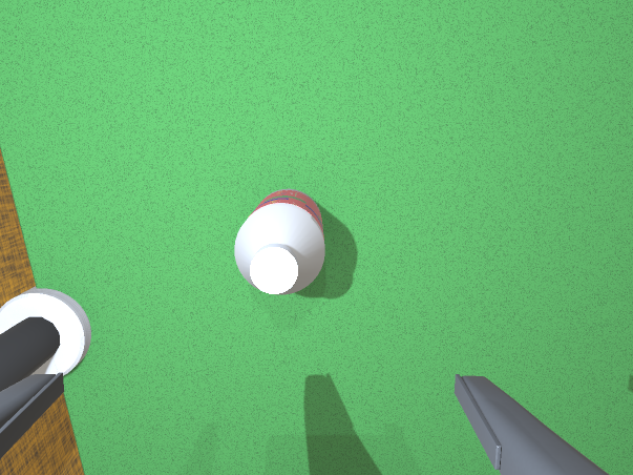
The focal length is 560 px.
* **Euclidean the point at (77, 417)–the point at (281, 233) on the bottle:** 35.8 cm
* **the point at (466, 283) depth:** 55.8 cm
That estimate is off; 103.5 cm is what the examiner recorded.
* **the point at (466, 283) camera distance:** 103.5 cm
